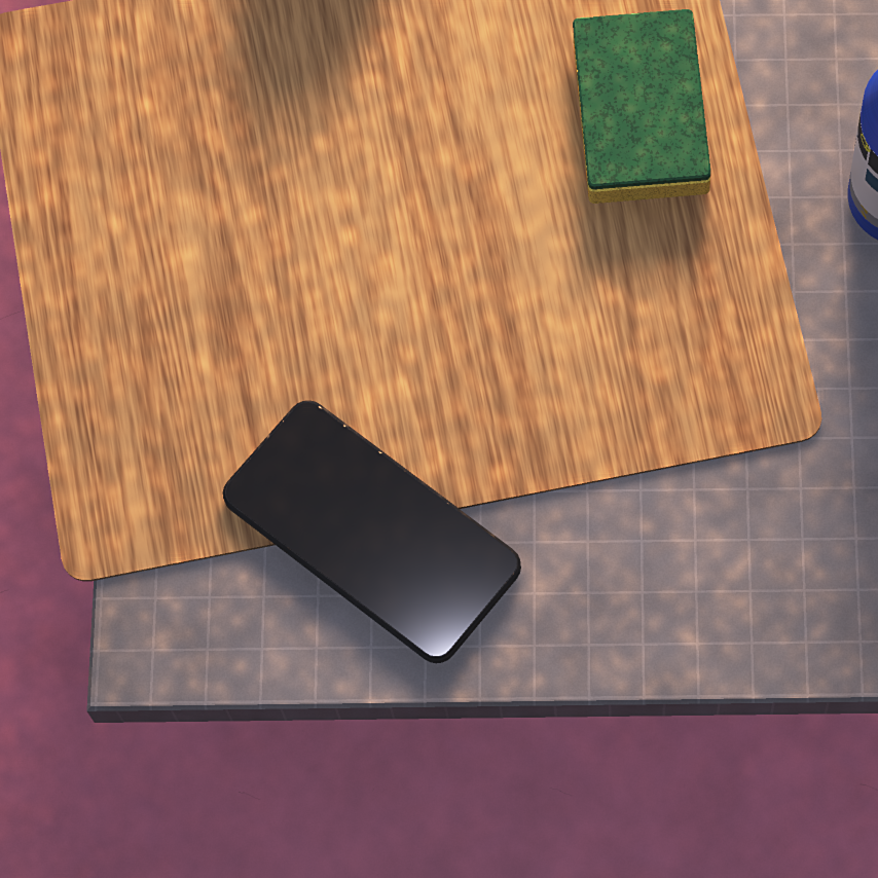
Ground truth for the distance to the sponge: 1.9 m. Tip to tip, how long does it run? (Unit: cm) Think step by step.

Depth = 190.0 cm (given)
Edge pixels: (633, 13), (650, 197)
Size in the image = sqrt((650 - 633)**2 + (197 - 13)**2) = 185 px
Focal length ~ 2940 px
Real size = depth * size in the image / focal length = 190.0 * 185 / 2940 = 12.0 cm
